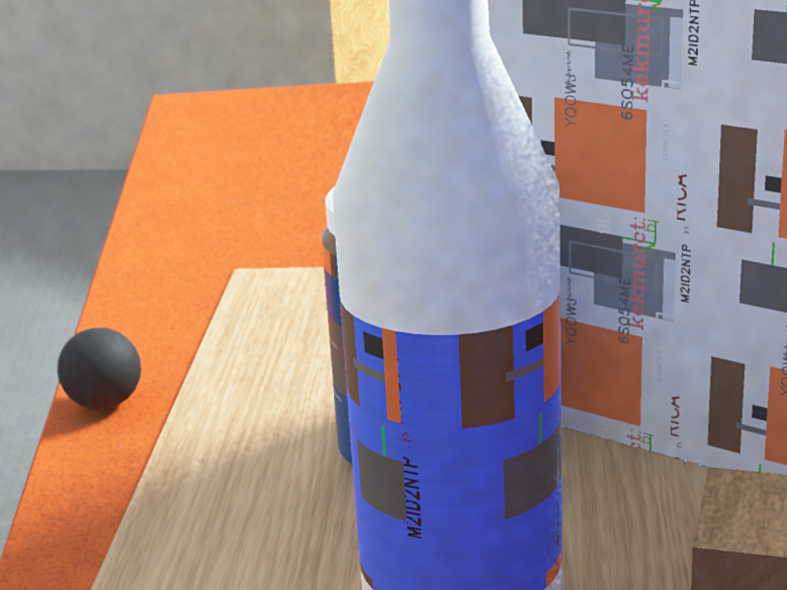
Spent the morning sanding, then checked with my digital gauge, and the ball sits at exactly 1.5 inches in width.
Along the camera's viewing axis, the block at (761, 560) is 19.5 inches out.
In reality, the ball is 1.5 inches wide.
